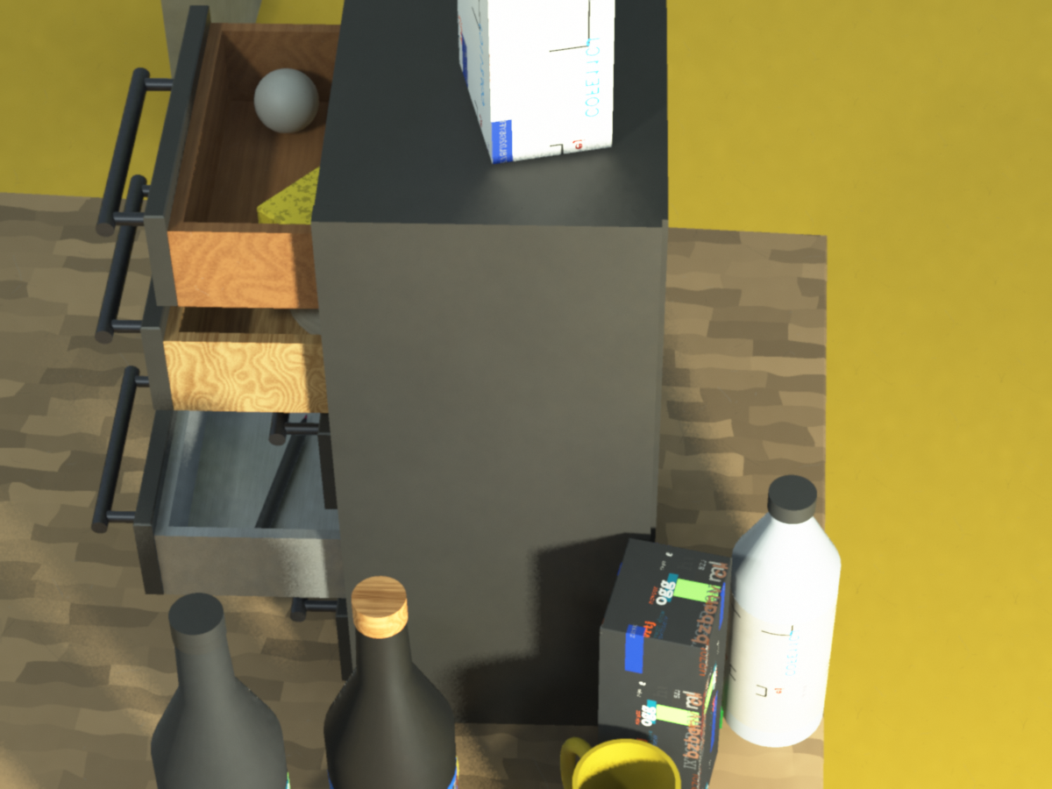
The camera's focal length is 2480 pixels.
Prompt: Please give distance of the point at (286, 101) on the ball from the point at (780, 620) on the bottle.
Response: 0.45 metres

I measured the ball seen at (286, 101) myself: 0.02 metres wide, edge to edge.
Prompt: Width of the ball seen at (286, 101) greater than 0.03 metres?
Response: No

